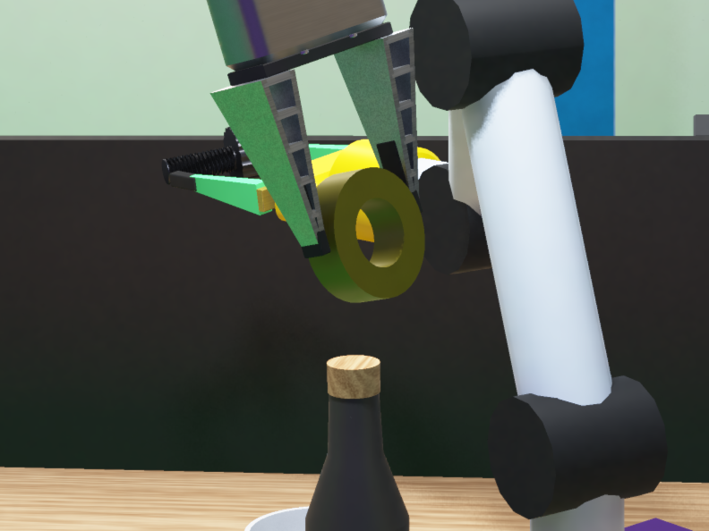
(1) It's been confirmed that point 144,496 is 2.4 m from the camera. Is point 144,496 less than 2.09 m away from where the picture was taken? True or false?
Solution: false
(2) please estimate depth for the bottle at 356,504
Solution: 1.77 m
